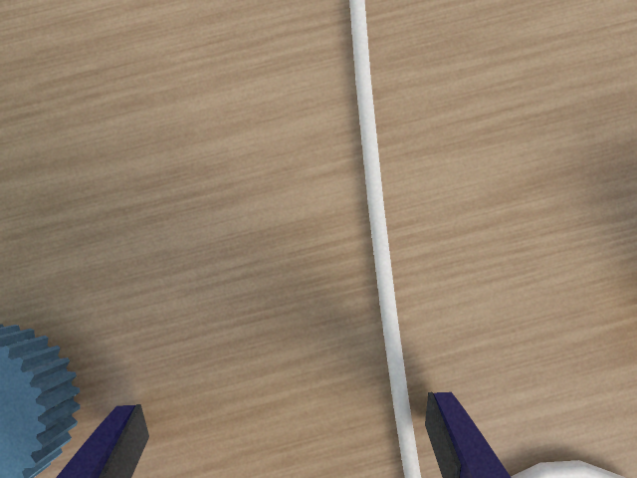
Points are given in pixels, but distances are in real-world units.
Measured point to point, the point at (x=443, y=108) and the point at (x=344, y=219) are 4.8 cm apart.
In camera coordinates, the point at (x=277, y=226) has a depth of 12.4 cm.
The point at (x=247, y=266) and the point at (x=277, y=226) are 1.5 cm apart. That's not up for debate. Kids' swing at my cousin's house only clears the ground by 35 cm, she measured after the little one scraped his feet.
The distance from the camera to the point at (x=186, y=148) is 12.1 cm.
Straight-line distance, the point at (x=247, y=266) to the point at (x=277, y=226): 1.5 cm.
